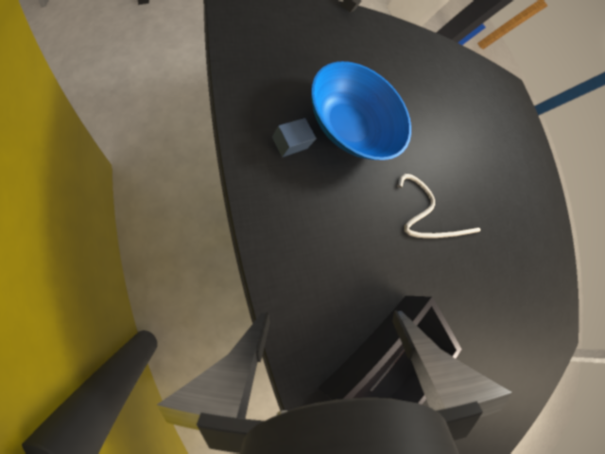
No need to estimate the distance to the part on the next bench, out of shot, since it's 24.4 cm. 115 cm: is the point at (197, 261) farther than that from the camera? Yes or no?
no
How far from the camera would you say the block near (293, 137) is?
28.1 cm
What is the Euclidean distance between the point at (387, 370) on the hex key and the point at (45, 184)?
65.3 cm
